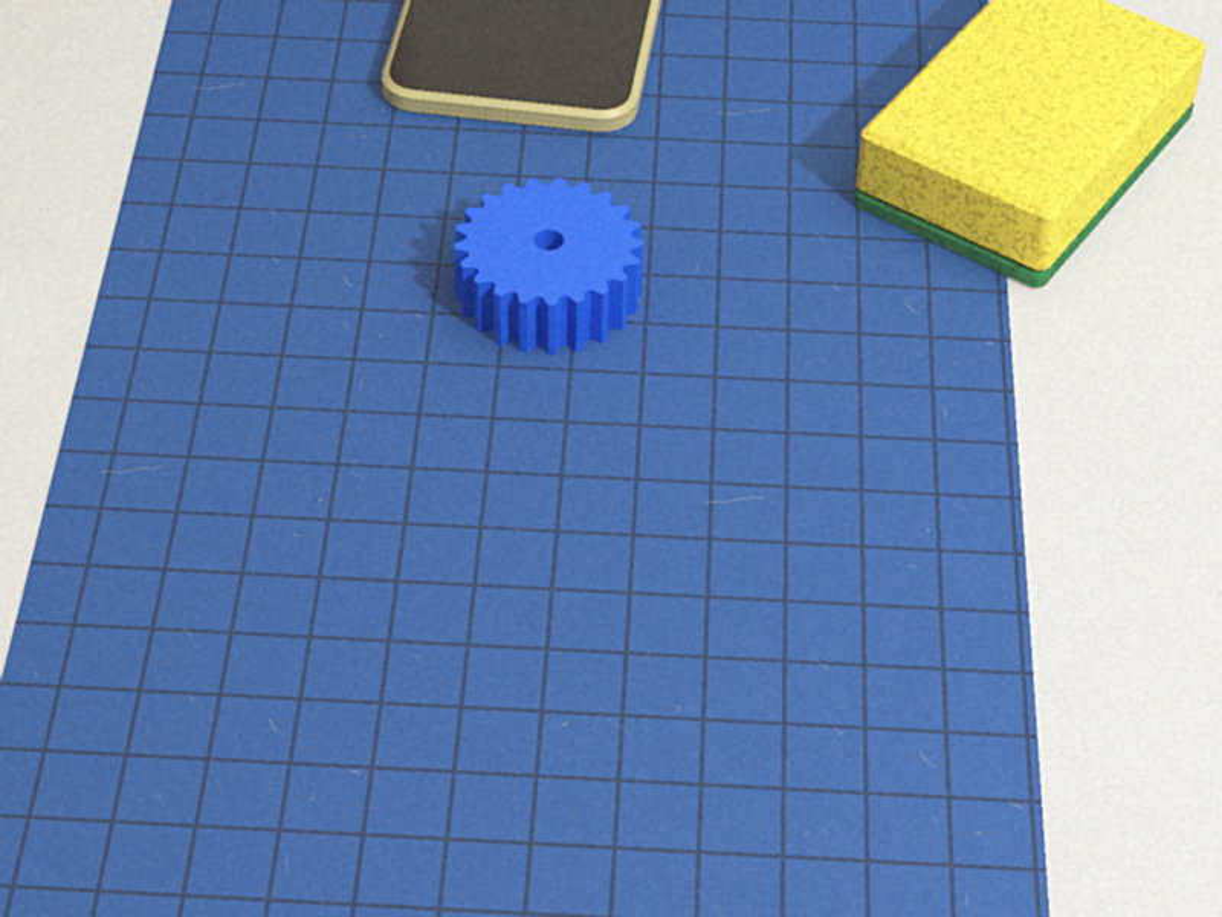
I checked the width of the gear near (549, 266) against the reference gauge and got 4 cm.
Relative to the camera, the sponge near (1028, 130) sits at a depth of 64 cm.
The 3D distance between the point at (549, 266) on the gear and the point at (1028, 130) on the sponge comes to 11 cm.
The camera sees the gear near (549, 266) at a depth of 61 cm.
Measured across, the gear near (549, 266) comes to 4 cm.
